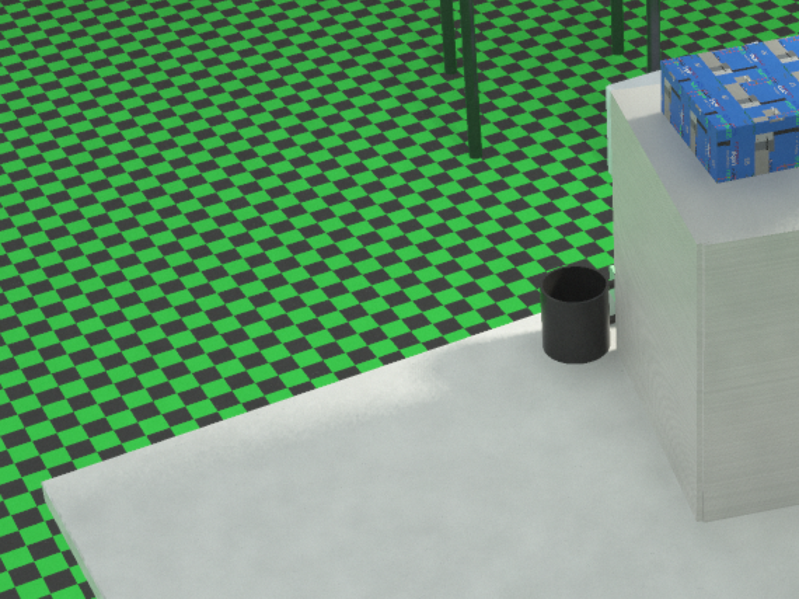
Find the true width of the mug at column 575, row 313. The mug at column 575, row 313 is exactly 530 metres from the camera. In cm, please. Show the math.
530 metres can't be right, so I'll go by the picture.
Distance from the camera ≈ 237.3 cm
Edge pixels: (541, 314), (614, 314)
Apparent size = 614 - 541 = 73 px
Focal length ≈ 2110 px
Physical size = distance from the camera * apparent size / focal length = 237.3 * 73 / 2110 = 8.2 cm
